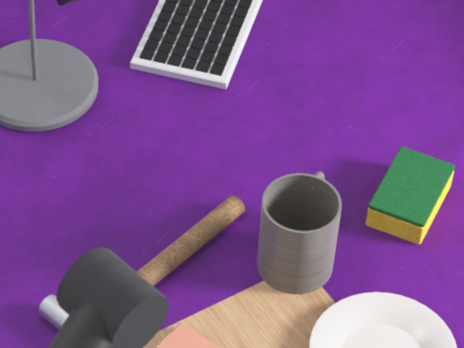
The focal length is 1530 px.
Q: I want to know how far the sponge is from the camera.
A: 5.9 feet.
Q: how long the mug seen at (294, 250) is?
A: 0.5 feet.
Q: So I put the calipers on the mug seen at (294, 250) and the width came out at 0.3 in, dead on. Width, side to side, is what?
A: It looks closer to 0.3 feet, so I'd double-check that 0.3 in.
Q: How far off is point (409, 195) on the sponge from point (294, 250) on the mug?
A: 0.6 feet.
